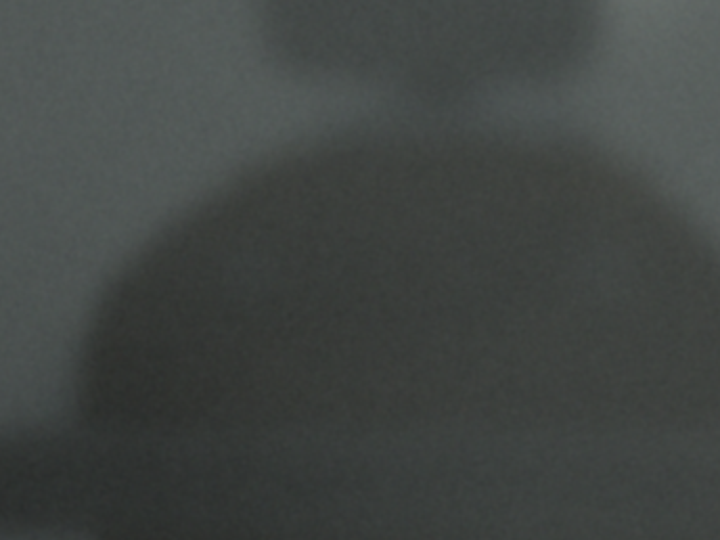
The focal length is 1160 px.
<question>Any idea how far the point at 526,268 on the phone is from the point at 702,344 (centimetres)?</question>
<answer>As the crow flies, the point at 526,268 on the phone to the point at 702,344 is 1.1 cm.</answer>
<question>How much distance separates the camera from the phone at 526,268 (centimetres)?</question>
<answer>Along the camera's viewing axis, the phone at 526,268 is 6.6 cm out.</answer>
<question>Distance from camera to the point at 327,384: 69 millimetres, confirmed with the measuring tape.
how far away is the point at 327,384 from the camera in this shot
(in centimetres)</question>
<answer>The point at 327,384 is at a depth of 6.9 cm.</answer>
